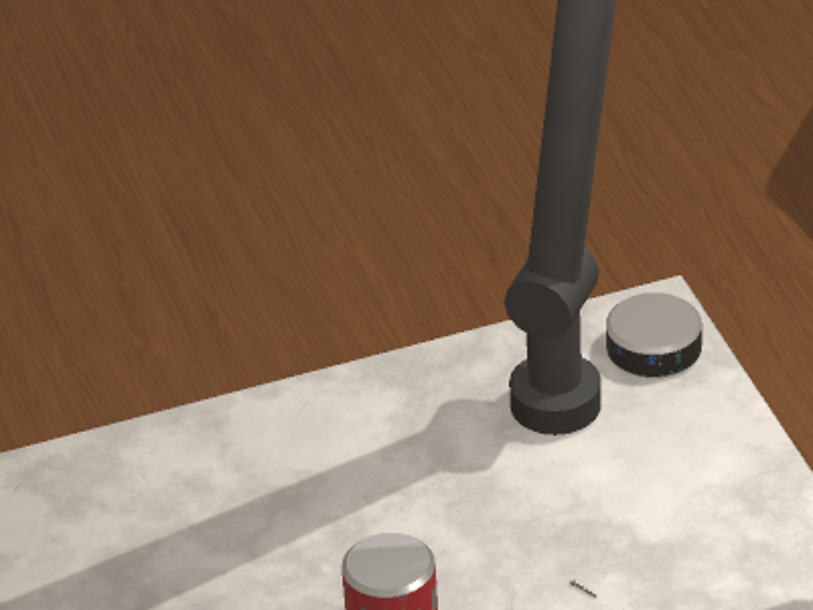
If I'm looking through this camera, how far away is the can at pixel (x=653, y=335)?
about 3.17m
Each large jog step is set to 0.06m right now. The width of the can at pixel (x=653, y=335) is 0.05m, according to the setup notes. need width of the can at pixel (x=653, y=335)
0.05m
